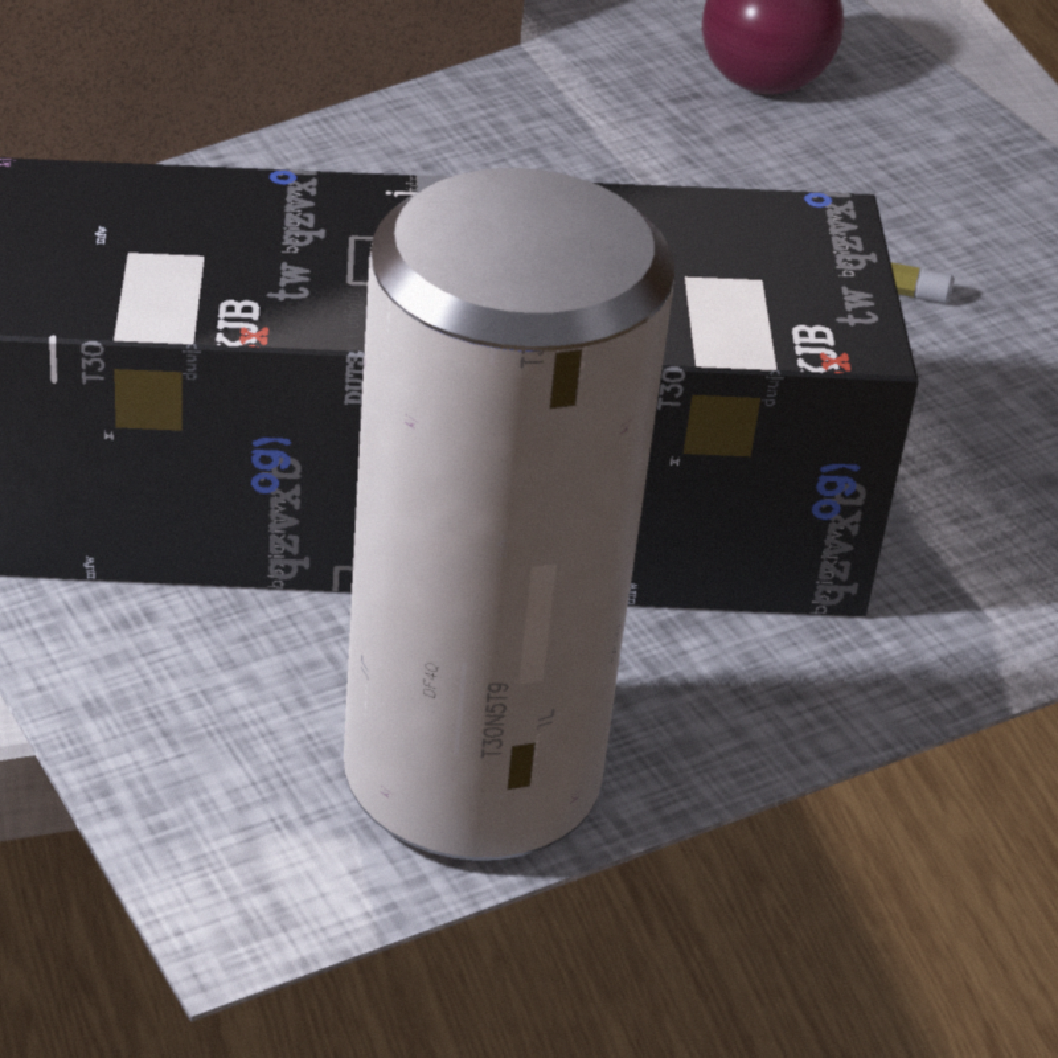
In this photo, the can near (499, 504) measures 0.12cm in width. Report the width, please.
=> Roughly 5.2cm. The 0.12cm figure must have the wrong number or unit.
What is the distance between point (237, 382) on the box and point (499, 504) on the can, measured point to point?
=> 10.3cm
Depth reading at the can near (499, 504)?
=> 45.7cm
